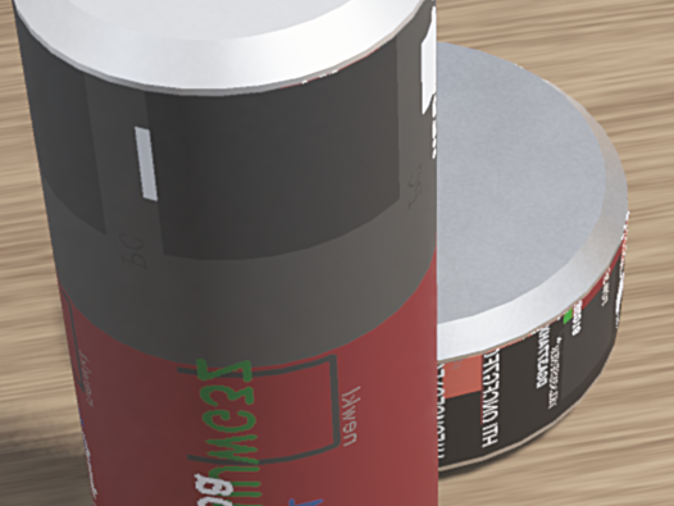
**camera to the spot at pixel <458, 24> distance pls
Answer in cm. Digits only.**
49

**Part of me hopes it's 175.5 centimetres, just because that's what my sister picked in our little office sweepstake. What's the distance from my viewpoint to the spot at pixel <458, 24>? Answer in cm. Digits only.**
49

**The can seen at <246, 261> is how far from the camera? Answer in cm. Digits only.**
28.8

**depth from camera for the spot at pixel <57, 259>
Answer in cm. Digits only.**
31.1

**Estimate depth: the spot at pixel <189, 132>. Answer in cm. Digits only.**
27.4

